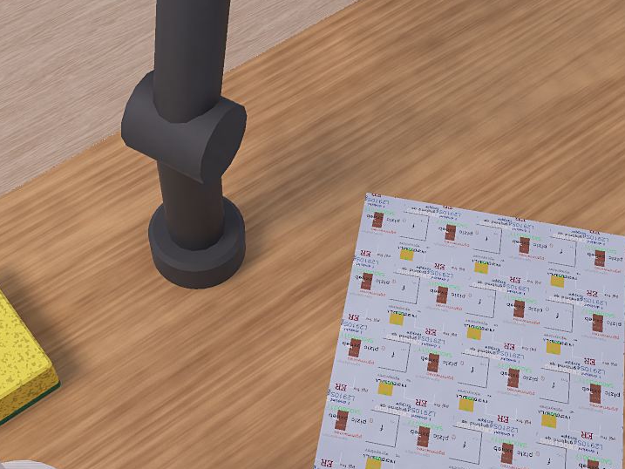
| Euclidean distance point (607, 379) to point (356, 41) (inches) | 14.9 |
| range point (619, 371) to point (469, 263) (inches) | 5.4 |
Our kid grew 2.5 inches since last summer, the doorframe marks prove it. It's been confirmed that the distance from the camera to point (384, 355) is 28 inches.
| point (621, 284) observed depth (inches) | 29.6 |
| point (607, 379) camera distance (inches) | 27.9 |
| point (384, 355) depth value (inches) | 28 |
